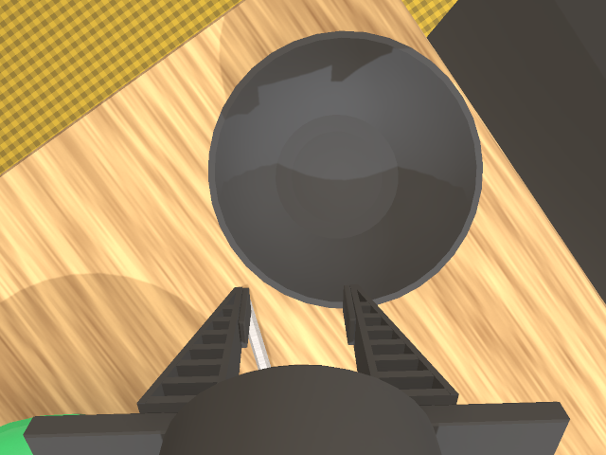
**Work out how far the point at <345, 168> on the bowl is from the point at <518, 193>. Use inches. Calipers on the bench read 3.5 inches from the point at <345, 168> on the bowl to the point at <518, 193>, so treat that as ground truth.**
3.5

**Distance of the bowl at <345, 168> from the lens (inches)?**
8.6

